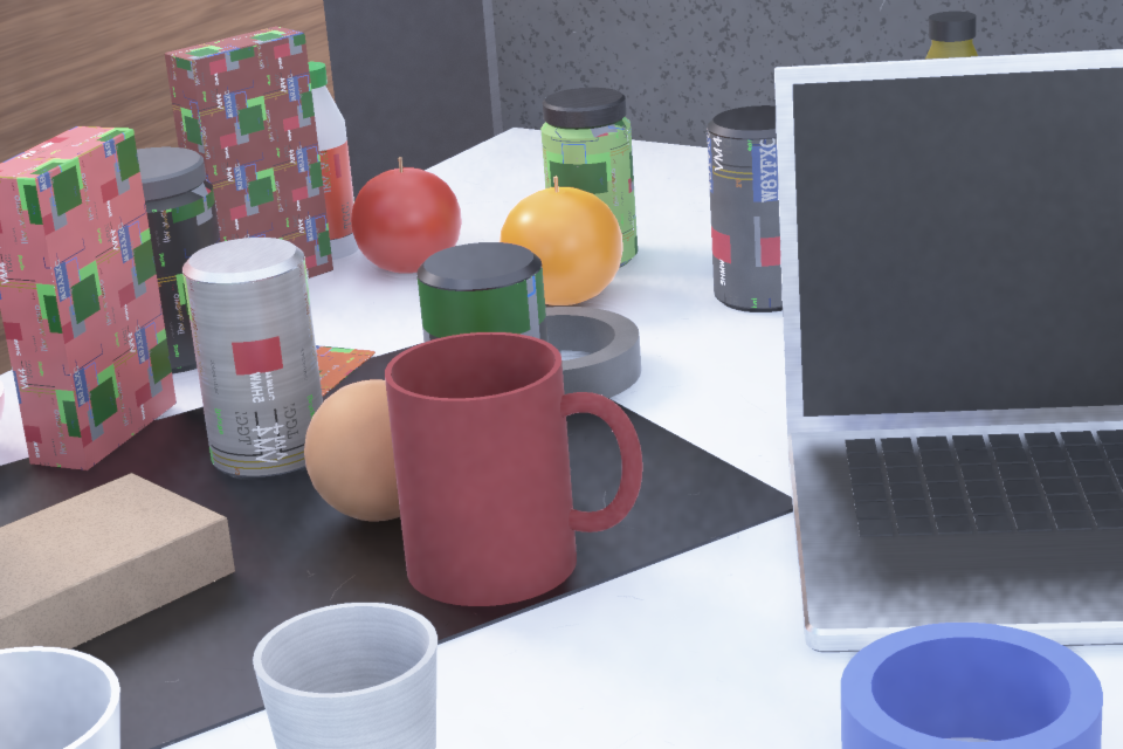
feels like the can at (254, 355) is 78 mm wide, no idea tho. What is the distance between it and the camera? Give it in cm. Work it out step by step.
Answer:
True size ≈ 6.4 cm
Edge pixels: (198, 366), (316, 351)
Apparent size = √((316 - 198)² + (366 - 351)²) = 119 px
Focal length ≈ 1990 px
Depth = focal length × true size / apparent size = 1990 × 6.4 / 119 = 107.0 cm
